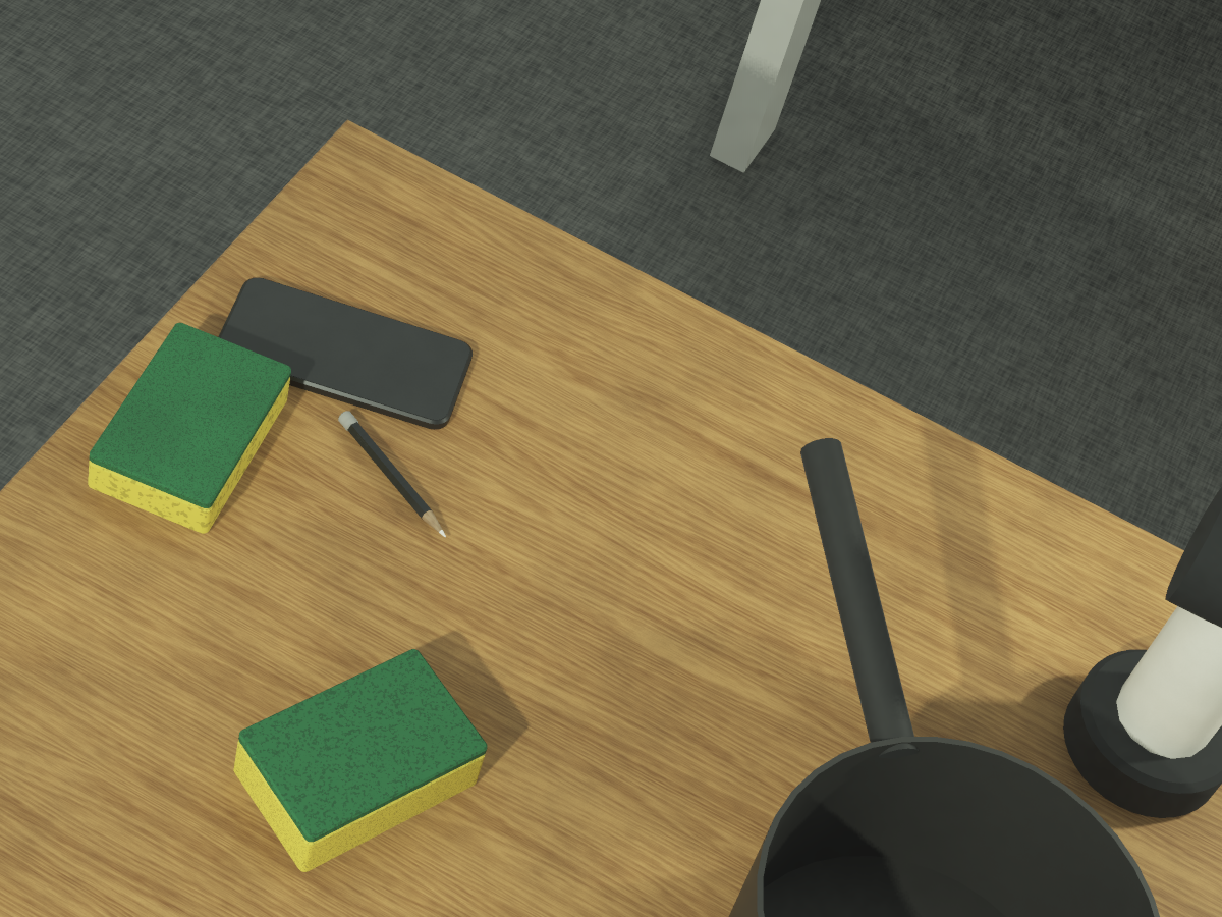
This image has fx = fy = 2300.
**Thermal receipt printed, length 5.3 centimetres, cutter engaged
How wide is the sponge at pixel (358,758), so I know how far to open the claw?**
7.7 centimetres

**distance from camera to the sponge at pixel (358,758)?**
114.9 centimetres

